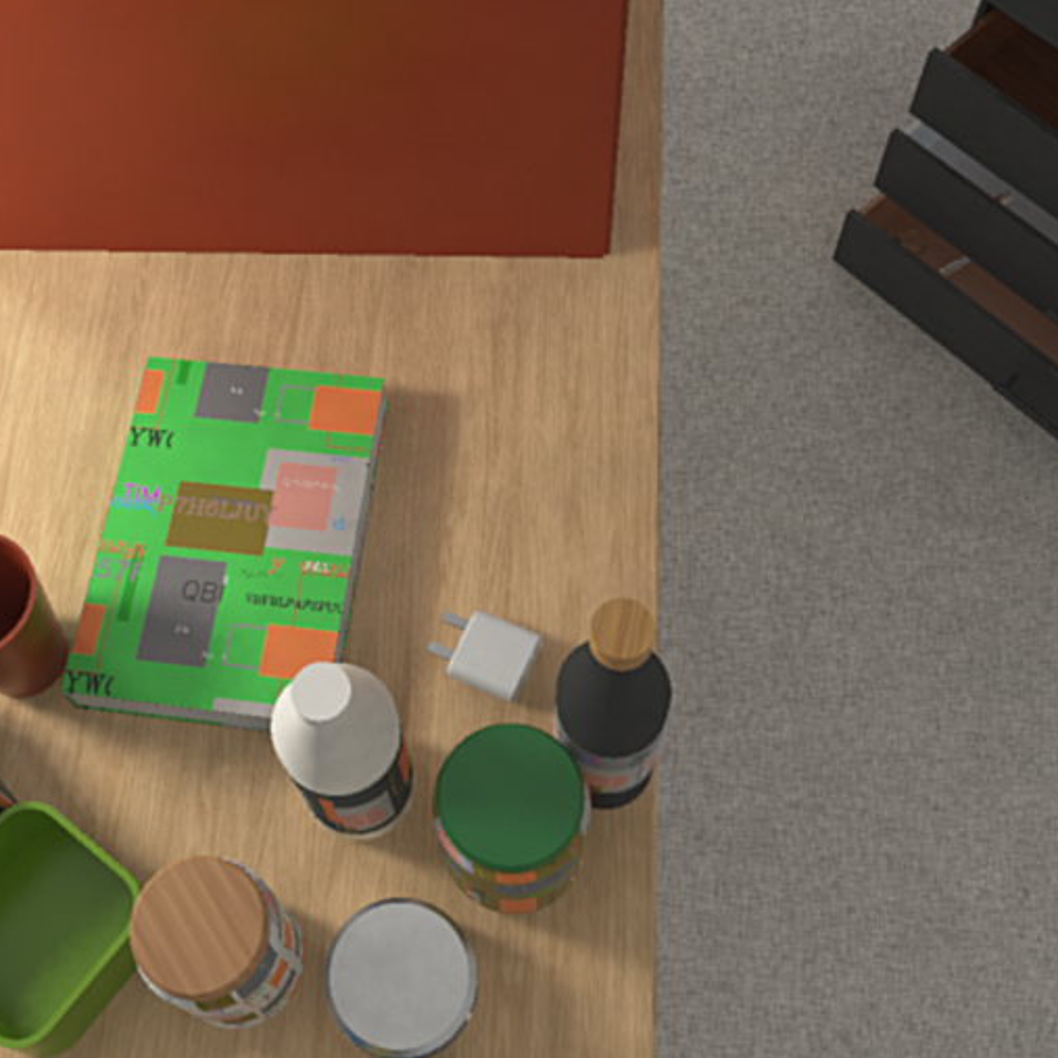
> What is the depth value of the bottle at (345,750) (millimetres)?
754 mm
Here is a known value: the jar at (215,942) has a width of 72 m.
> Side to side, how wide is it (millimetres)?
That 72 m doesn't fit this picture. I'd estimate 72 mm.
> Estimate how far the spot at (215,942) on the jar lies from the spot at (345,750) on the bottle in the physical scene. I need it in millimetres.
115 mm
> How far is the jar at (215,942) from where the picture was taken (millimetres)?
745 mm
